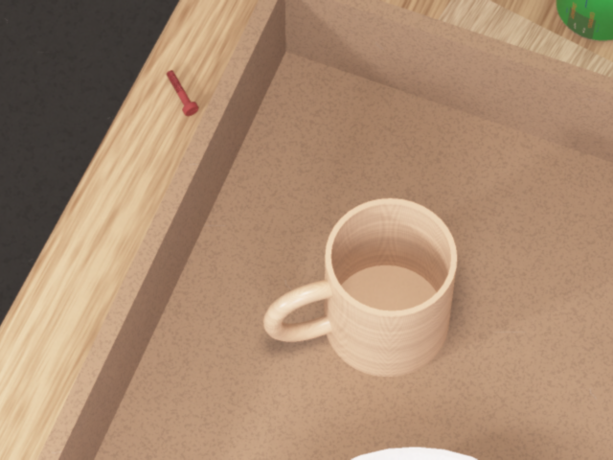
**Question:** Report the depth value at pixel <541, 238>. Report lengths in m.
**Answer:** 1.34 m.

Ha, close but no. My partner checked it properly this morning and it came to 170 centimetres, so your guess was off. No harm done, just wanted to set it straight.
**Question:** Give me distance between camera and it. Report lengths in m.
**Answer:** 1.7 m.

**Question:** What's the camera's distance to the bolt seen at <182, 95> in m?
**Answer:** 1.75 m.

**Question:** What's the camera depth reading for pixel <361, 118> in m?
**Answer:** 1.75 m.

